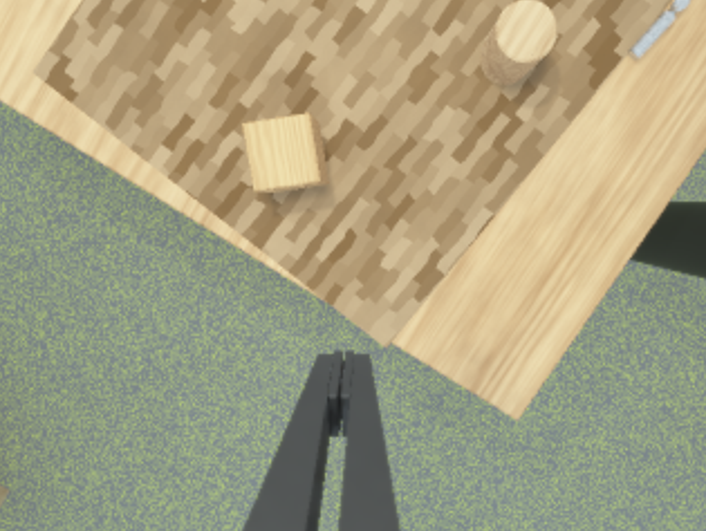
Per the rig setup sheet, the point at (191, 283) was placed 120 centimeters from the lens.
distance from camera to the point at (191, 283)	120 centimeters
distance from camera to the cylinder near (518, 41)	29.6 centimeters
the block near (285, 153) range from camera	33.3 centimeters
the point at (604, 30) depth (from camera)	34.5 centimeters
